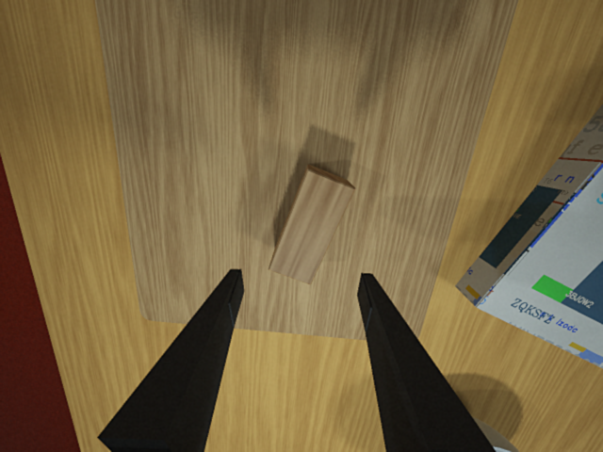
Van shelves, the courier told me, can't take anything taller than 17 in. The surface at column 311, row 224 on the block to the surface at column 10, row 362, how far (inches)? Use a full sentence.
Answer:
The vector from the surface at column 311, row 224 on the block to the surface at column 10, row 362 has a length of 77.4 in.
